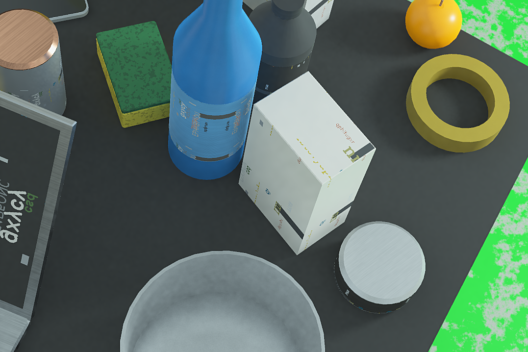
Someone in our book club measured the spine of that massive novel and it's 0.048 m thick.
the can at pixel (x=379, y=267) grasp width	0.083 m.
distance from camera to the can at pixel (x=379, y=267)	0.974 m.
